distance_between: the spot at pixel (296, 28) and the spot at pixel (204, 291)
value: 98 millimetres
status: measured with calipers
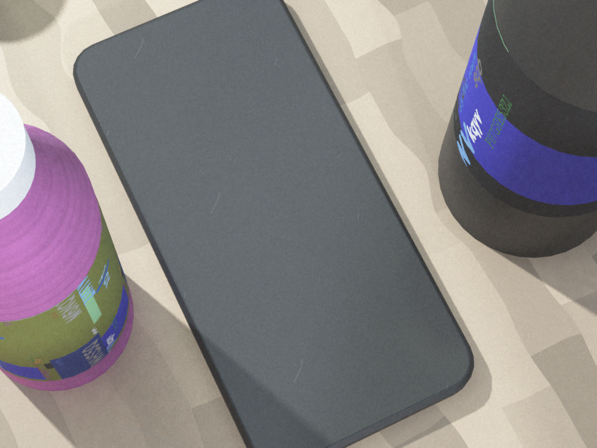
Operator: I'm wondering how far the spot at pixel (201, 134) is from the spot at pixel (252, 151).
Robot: About 18 millimetres
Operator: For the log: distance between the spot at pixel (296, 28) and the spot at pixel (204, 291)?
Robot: 98 millimetres
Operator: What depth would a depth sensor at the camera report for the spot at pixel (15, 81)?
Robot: About 446 millimetres
